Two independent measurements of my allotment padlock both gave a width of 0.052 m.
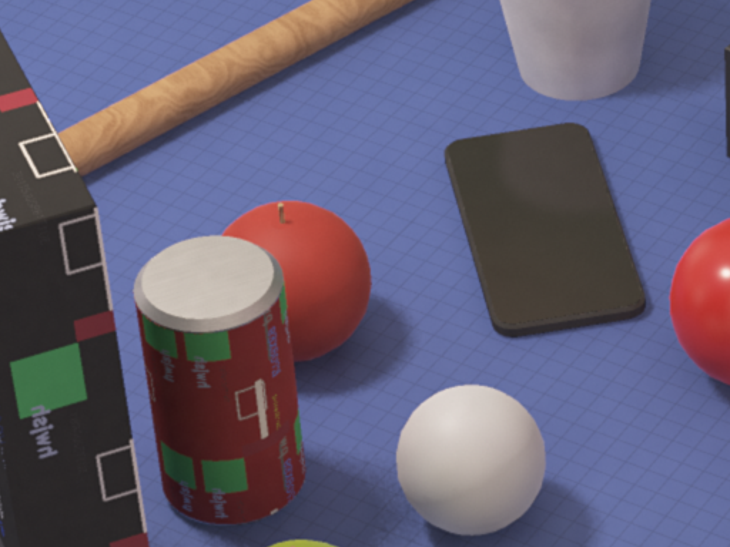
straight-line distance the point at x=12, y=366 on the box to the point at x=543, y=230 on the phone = 0.48 m
